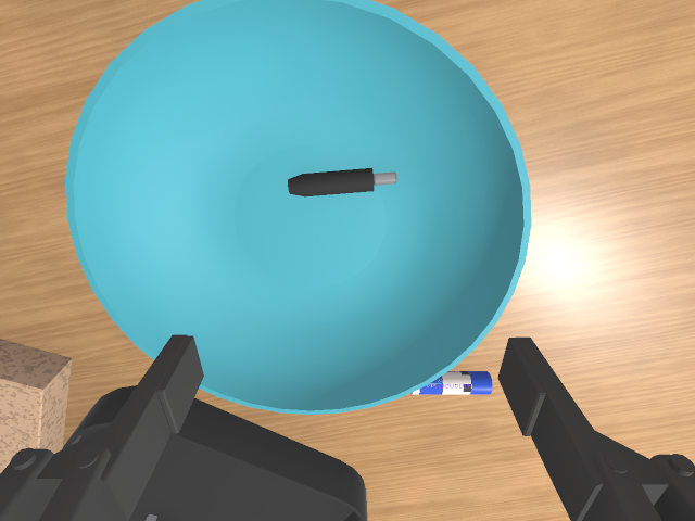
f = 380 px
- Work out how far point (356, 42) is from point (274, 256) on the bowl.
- 11 cm
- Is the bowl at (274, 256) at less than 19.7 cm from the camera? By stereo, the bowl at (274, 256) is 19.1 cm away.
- Yes
